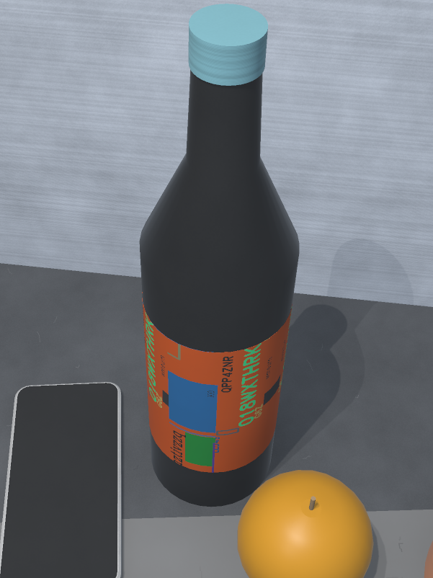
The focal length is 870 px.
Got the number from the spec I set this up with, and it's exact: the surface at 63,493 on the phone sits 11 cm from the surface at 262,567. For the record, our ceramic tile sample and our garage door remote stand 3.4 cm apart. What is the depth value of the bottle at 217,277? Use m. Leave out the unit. 0.307
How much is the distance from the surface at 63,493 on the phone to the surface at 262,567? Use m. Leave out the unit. 0.11
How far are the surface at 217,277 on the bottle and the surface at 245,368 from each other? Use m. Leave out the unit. 0.052
